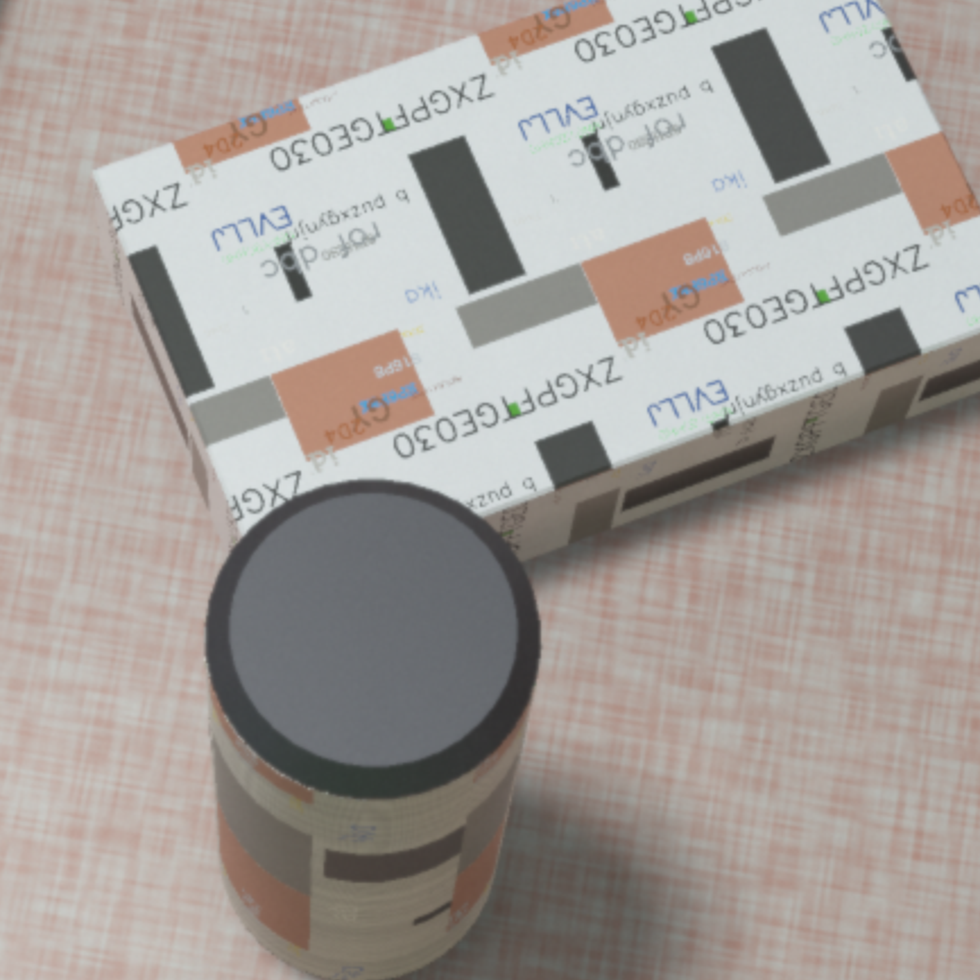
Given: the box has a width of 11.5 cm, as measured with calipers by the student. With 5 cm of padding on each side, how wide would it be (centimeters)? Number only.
21.5
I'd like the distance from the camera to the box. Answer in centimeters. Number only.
81
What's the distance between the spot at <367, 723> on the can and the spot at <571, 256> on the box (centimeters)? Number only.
19
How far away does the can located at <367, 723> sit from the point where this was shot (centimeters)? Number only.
65.9
